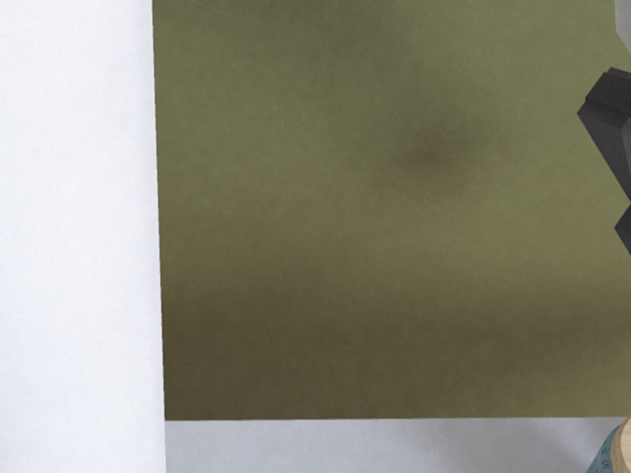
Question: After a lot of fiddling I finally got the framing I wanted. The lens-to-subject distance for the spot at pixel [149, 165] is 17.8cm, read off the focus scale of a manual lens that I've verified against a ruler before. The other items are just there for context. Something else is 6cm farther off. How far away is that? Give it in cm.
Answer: 23.8cm.

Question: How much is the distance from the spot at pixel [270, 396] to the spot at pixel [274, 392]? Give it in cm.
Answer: 1.3cm.

